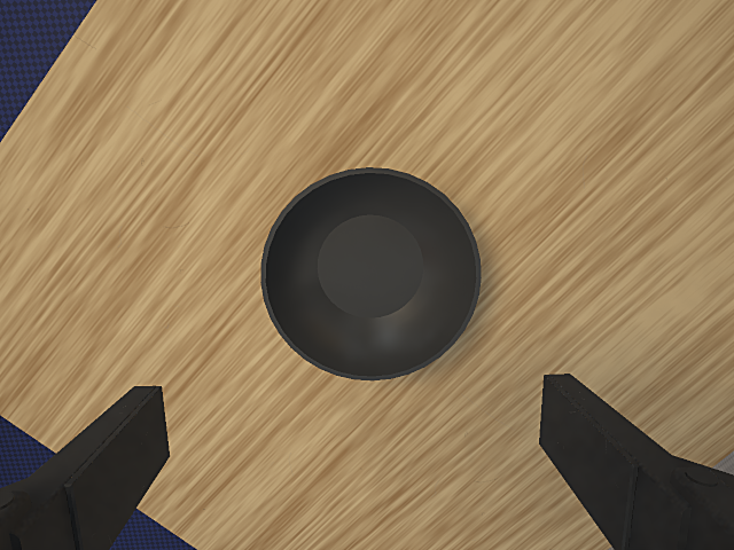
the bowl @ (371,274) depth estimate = 29.7 cm
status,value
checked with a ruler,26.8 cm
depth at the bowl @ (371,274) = 26.8 cm
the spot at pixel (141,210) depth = 26.2 cm
